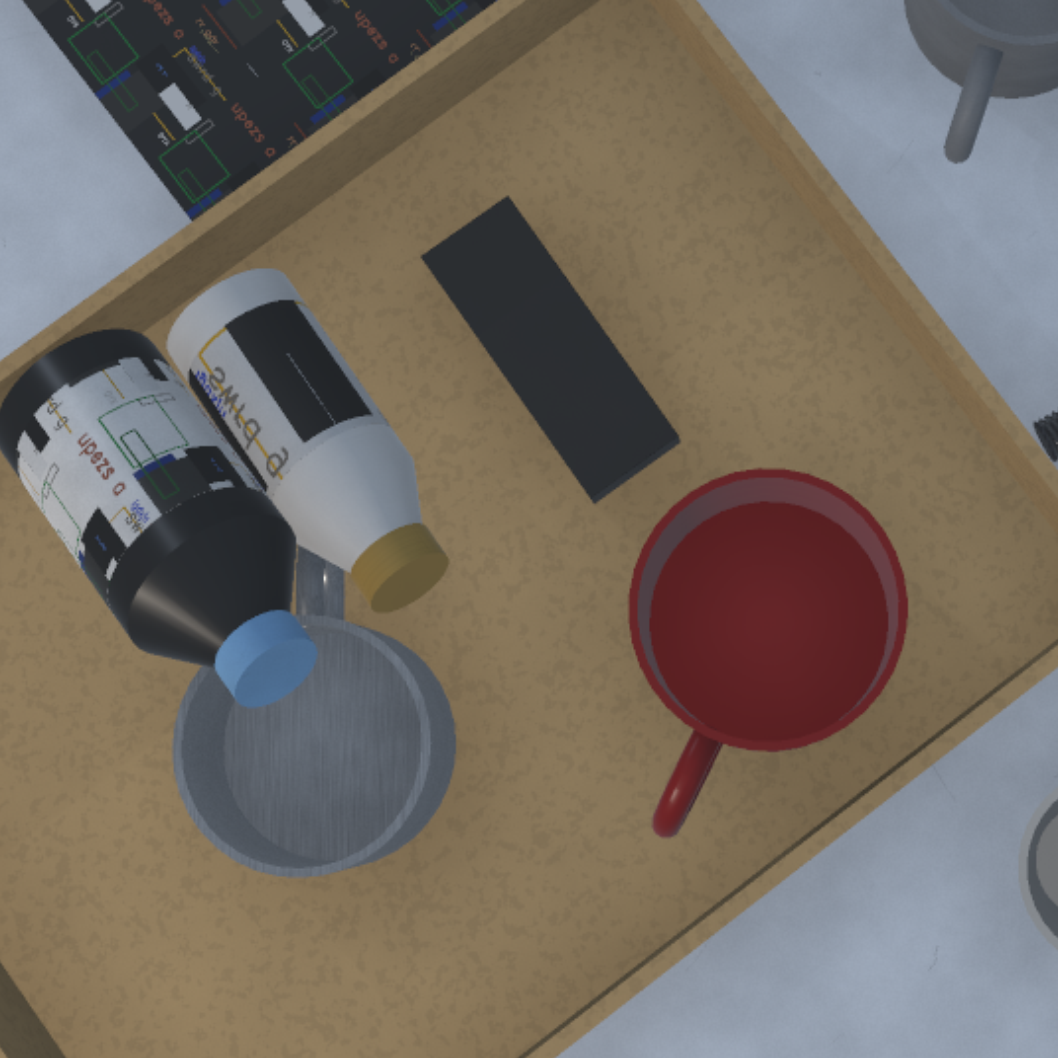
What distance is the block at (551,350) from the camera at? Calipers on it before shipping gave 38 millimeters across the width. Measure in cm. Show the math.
Actual span ≈ 3.8 cm (from the question)
Edges: (508, 379), (595, 317)
Span in the image = √((595 - 508)² + (379 - 317)²) = 107 px
Focal length ≈ 3320 px
Distance from the camera = focal length × actual span / span in the image = 3320 × 3.8 / 107 = 117.9 cm
